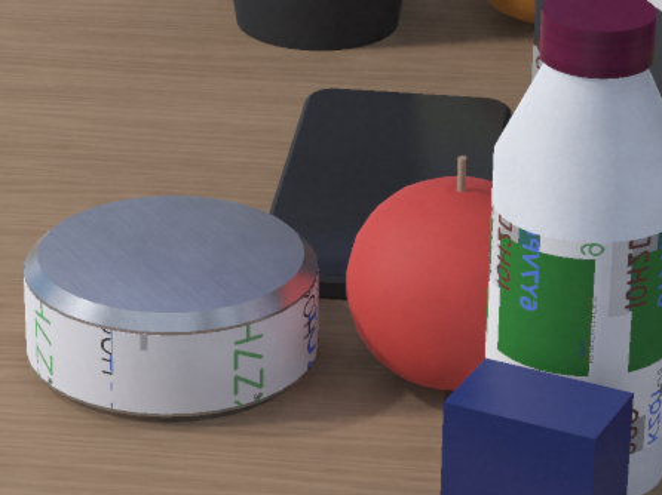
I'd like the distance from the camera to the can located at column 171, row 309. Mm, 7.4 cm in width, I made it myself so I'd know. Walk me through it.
Real span: about 7.4 cm, as given
Opposite edges: (25, 309), (316, 309)
Apparent span = 316 - 25 = 291 px
Focal length: about 2970 px
Distance = focal length * real span / apparent span = 2970 * 7.4 / 291 = 75.5 cm
